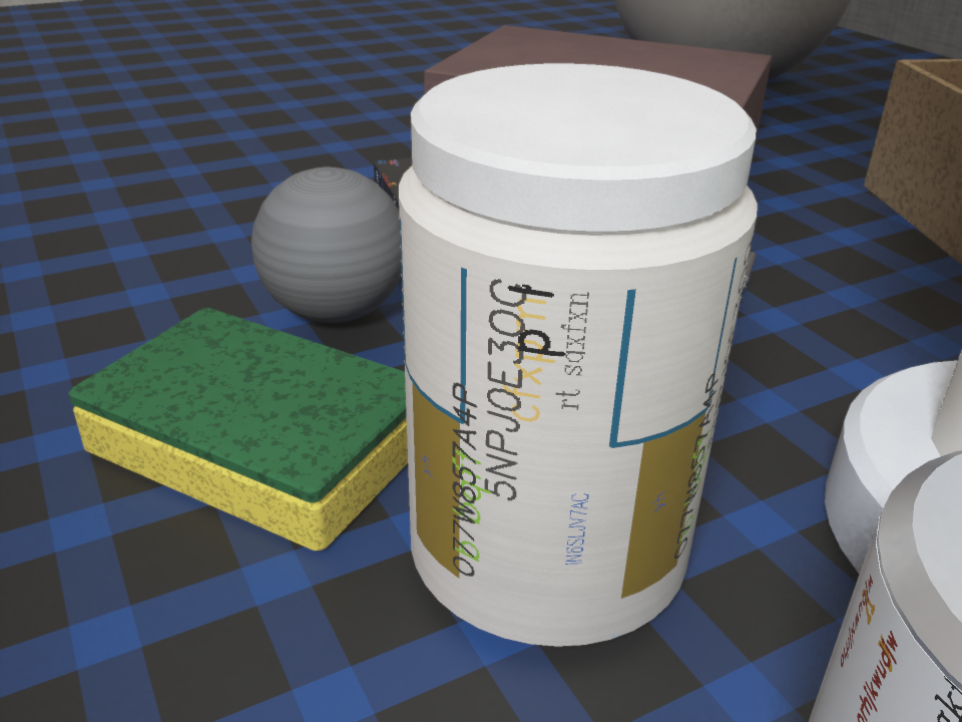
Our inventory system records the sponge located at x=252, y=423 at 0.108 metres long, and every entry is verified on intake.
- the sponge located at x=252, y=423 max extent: 0.108 metres.
